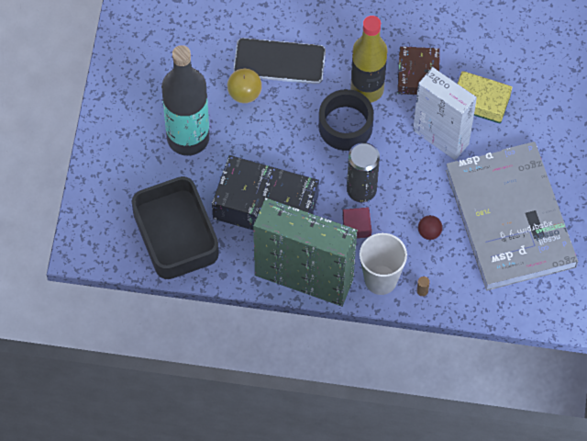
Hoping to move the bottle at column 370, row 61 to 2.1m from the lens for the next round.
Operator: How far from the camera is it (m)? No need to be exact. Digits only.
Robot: 3.9
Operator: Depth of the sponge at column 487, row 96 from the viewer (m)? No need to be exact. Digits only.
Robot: 4
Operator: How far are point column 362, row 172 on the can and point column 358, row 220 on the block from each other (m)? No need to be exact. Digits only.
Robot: 0.1
